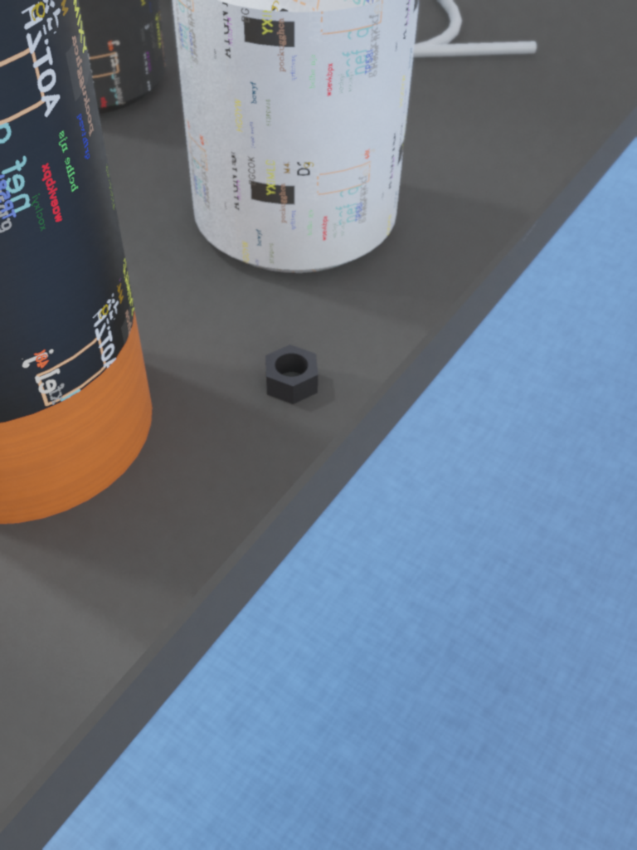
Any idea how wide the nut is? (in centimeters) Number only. 1.6
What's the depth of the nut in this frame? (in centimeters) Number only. 27.2
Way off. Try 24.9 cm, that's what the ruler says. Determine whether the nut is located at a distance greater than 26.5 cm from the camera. no
